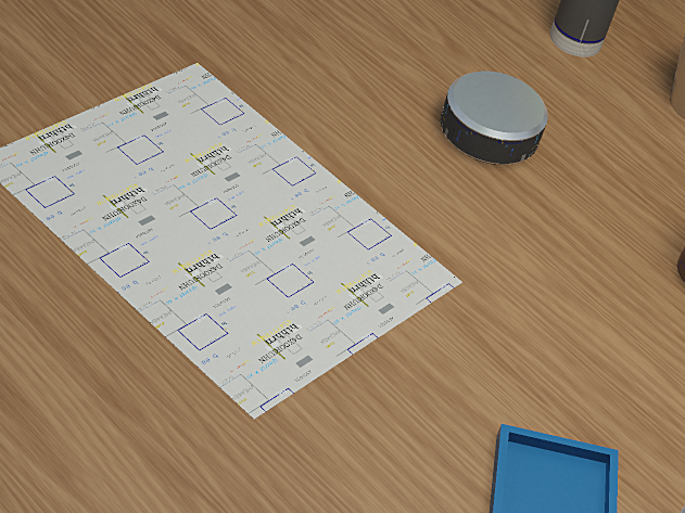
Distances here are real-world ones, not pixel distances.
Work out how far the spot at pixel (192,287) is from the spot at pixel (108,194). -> about 4.2 inches
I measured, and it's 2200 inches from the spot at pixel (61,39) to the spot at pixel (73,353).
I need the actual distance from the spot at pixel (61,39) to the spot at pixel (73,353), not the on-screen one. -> That 2200 inches doesn't fit this picture. I'd estimate 12.8 inches.
